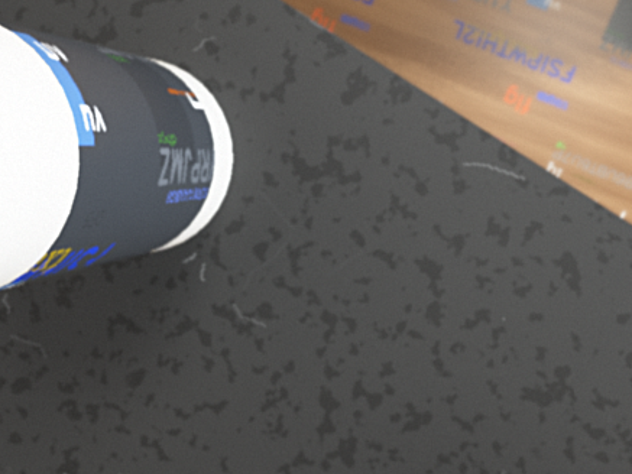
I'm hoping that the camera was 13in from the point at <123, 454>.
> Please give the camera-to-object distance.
12in.
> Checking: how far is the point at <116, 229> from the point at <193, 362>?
3in.
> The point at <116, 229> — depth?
9in.
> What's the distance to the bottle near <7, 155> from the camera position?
7in.
